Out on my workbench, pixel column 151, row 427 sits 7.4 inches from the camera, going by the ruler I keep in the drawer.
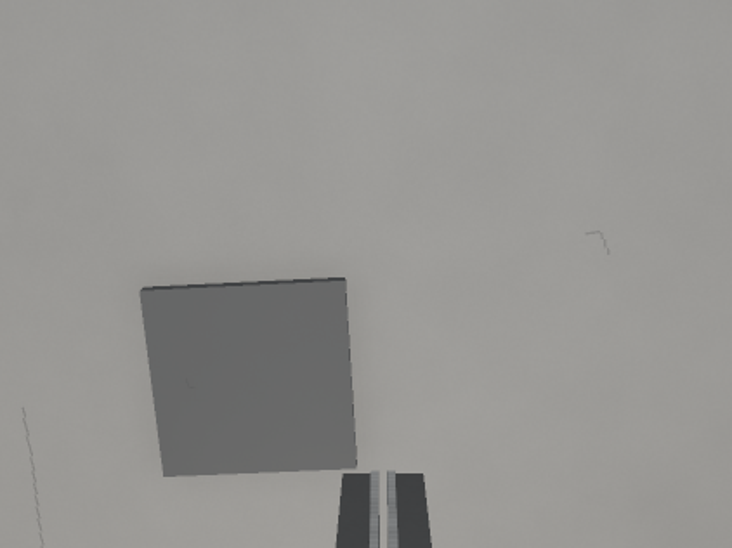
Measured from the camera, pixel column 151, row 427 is 7.4 inches away.
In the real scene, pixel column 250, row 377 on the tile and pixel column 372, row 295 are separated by 1.4 inches, point to point.
